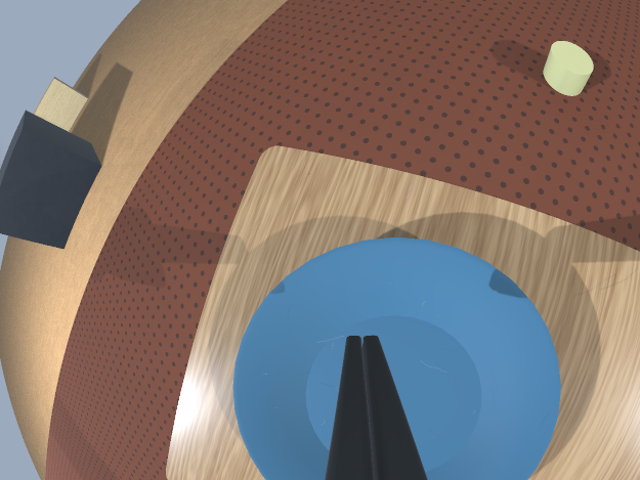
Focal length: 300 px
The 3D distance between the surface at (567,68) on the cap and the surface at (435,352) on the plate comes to 7.2 inches.
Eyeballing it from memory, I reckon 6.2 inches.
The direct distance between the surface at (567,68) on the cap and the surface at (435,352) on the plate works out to 7.2 inches.
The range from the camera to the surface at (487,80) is 6 inches.
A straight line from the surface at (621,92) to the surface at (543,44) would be 2.7 inches long.
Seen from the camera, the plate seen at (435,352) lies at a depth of 5.2 inches.
